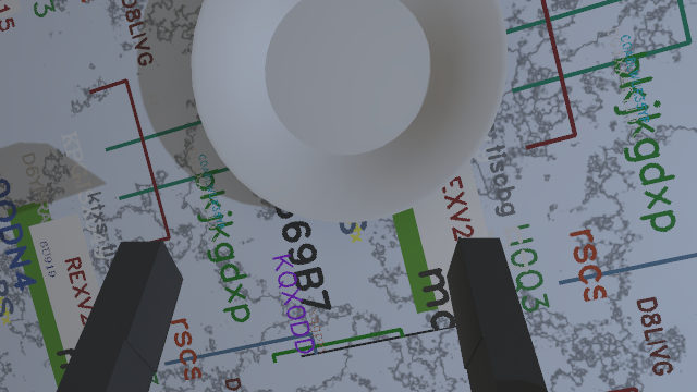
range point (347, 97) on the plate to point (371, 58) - 2.3 centimetres
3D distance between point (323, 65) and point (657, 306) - 20.8 centimetres
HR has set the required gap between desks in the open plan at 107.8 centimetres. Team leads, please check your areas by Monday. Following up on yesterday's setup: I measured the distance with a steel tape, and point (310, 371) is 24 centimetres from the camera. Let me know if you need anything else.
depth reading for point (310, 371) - 24 centimetres
